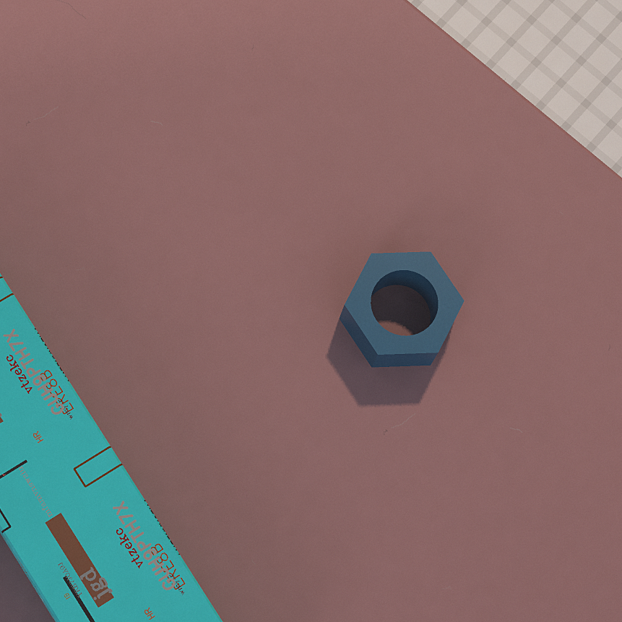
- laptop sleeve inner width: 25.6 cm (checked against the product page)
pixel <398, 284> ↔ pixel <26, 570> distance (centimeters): 17.8
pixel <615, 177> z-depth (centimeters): 76.1
